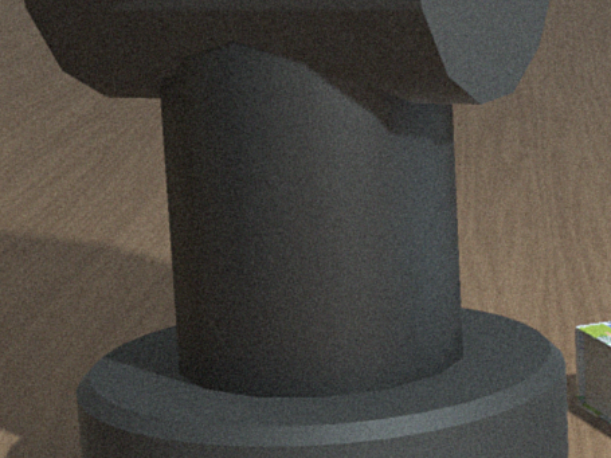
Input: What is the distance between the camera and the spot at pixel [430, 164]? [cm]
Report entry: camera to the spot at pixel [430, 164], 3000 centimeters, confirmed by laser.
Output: It looks closer to 54 centimeters, so I'd double-check that 3000 centimeters.
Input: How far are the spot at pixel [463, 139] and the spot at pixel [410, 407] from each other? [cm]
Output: 65 centimeters.
